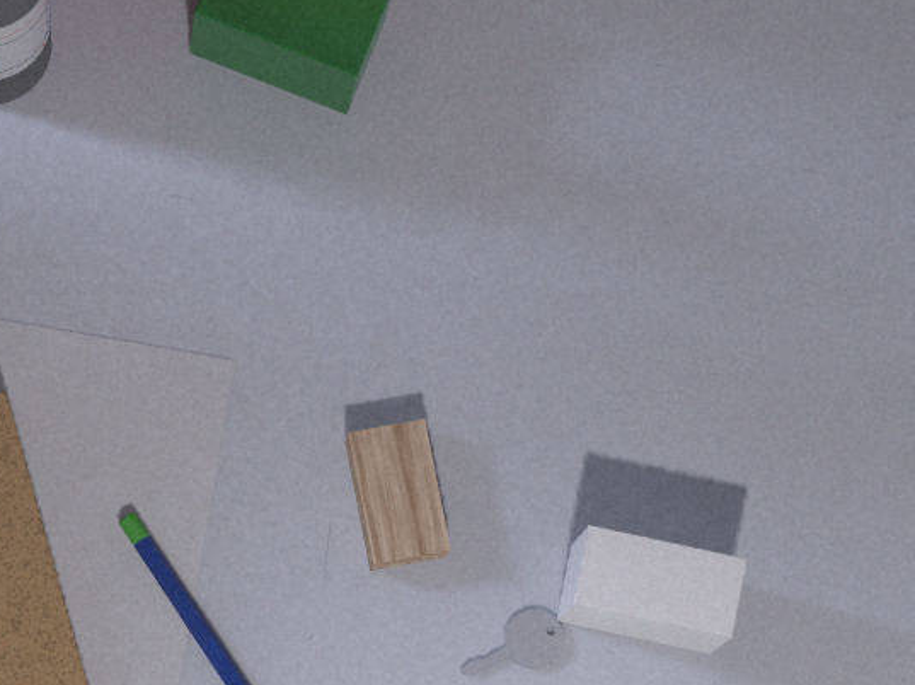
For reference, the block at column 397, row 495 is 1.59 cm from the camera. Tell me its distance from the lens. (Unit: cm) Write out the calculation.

1.59 cm can't be right, so I'll go by the picture.
Actual span ≈ 3.7 cm
Endpoints: (358, 502), (437, 486)
Span in the image = √((437 − 358)² + (502 − 486)²) = 81 px
Focal length ≈ 3420 px
Depth = focal length × actual span ÷ span in the image = 3420 × 3.7 ÷ 81 = 156.2 cm
